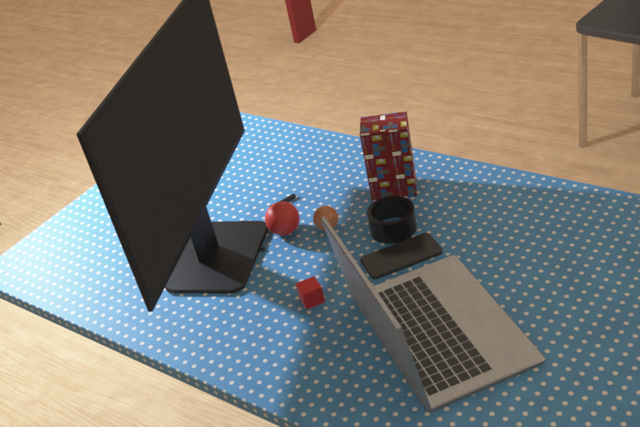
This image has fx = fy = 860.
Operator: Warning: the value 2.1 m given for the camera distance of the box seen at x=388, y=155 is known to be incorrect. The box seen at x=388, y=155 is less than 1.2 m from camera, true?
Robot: No
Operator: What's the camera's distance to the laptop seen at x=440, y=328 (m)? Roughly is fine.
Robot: 1.5 m
